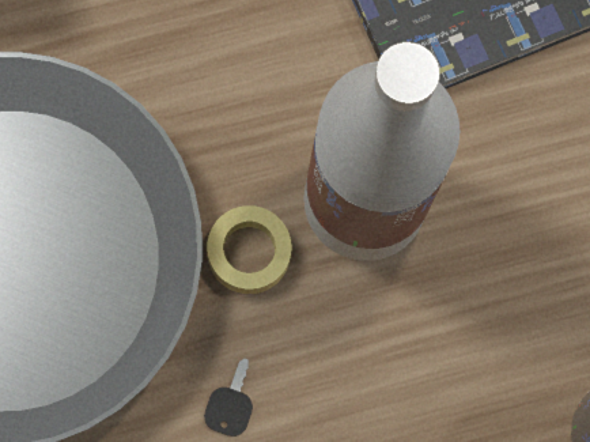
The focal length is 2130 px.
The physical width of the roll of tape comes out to 4.9 cm.
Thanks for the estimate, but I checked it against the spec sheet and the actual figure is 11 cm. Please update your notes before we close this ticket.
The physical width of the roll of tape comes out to 11 cm.
